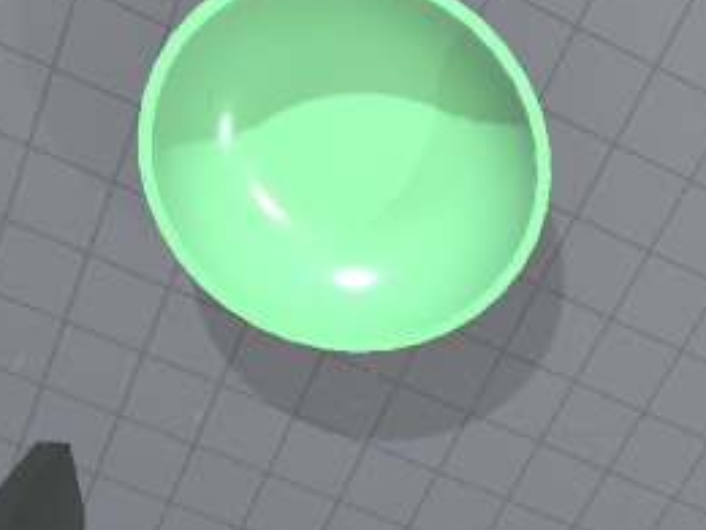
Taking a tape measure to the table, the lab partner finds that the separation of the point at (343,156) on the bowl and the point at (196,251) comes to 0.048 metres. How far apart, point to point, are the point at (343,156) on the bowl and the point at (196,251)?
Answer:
0.048 metres
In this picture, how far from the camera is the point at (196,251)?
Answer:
0.384 metres
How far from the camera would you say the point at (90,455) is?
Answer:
0.447 metres
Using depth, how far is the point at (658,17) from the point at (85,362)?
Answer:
0.2 metres
